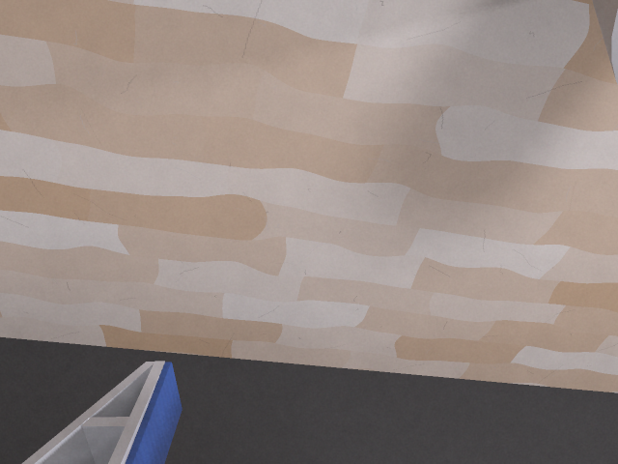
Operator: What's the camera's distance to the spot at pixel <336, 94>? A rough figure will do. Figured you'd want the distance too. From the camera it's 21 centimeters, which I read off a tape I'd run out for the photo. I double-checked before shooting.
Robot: 21 centimeters
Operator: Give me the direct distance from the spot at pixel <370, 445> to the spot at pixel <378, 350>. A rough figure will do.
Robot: 5 centimeters
